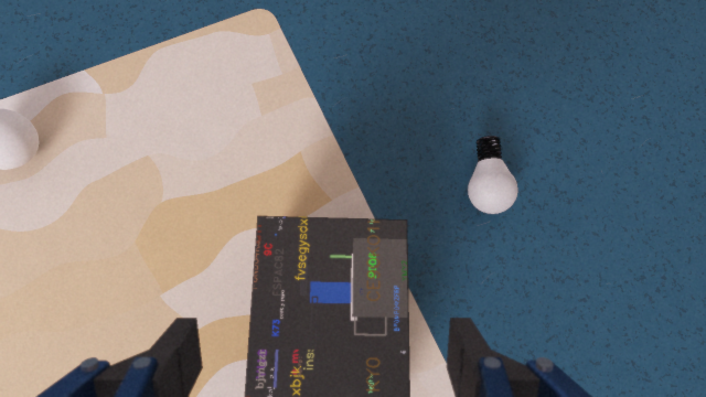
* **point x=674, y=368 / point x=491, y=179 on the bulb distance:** 17.8 centimeters.
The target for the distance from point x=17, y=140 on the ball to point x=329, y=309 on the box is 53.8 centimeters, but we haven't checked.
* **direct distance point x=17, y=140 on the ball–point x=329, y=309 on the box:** 23 centimeters.
